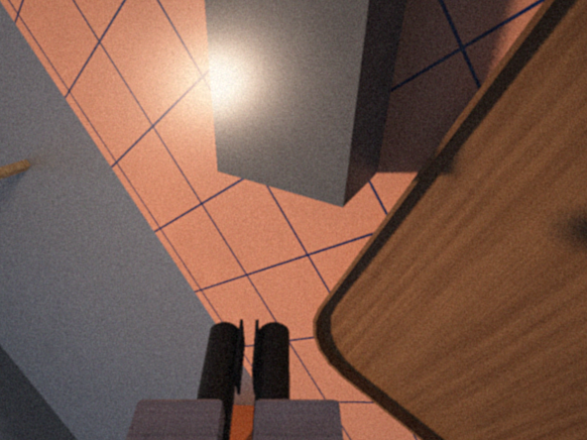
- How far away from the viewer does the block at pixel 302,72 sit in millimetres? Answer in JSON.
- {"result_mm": 126}
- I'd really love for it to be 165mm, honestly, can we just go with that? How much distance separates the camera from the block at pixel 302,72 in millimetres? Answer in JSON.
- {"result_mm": 126}
